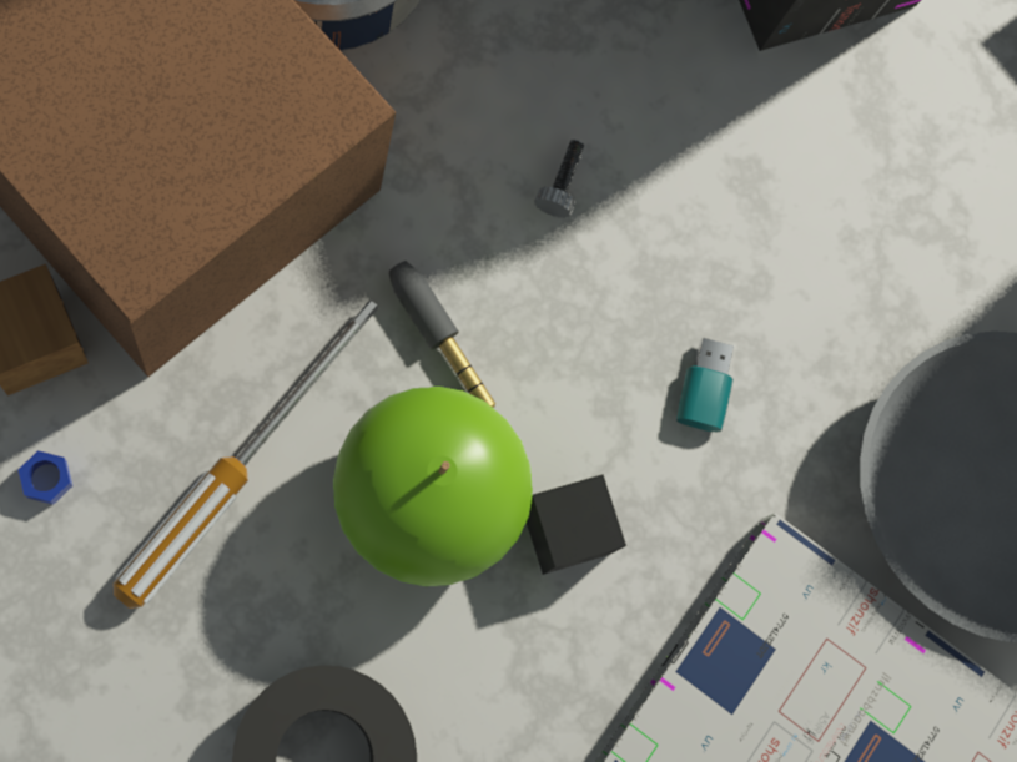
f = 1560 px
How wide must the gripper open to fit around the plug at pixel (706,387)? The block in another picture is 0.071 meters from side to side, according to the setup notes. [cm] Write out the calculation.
Depth: about 56.4 cm
Endpoints: (685, 380), (730, 389)
Span in pixels = sqrt((730 - 685)^2 + (389 - 380)^2) = 46 px
Physical span = depth * span in pixels / focal length = 56.4 * 46 / 1560 = 1.7 cm
